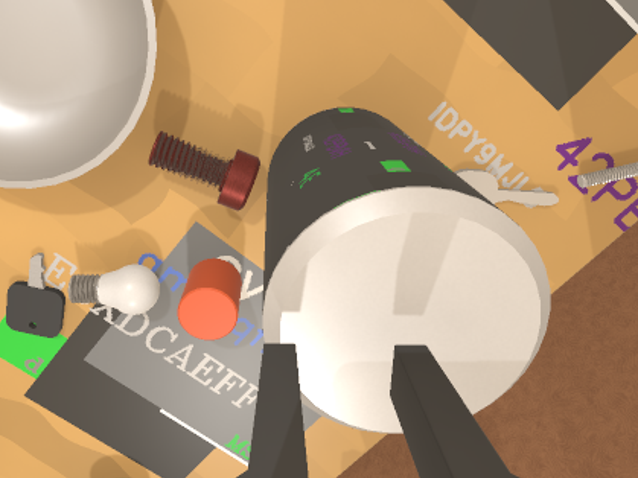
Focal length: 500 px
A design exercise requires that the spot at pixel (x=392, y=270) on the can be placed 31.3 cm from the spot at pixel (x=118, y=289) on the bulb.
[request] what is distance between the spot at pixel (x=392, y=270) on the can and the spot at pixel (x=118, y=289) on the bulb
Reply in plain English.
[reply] It comes to 15.1 cm.
